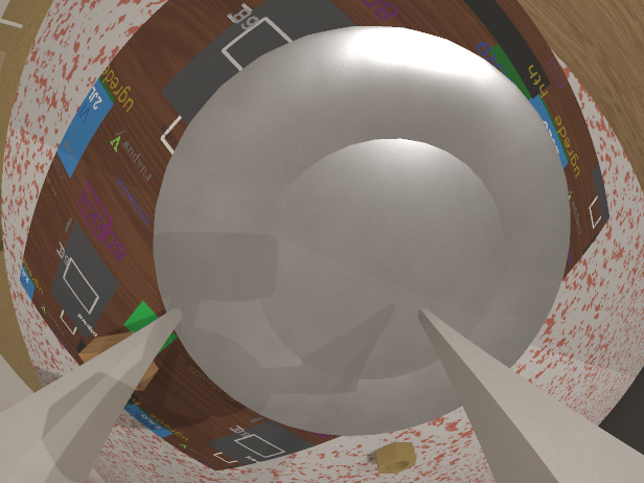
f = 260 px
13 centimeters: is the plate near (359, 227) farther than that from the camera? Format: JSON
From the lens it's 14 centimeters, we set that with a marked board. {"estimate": true}
